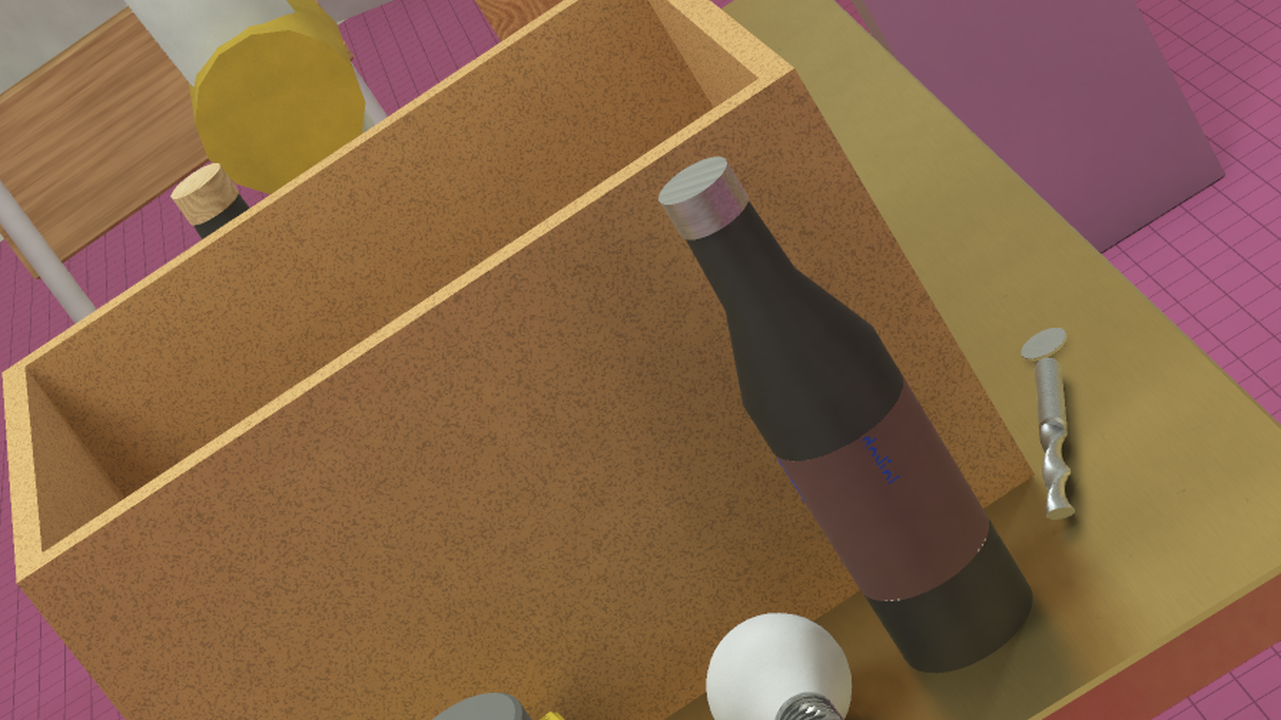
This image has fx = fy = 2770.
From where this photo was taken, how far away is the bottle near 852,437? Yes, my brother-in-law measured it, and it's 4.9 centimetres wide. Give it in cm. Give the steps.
Actual size = 4.9 cm (from the question)
Endpoints: (771, 452), (901, 372)
Size in pixels = √((901 − 771)² + (452 − 372)²) = 153 px
Depth = focal length × actual size / size in pixels = 2770 × 4.9 / 153 = 88.7 cm
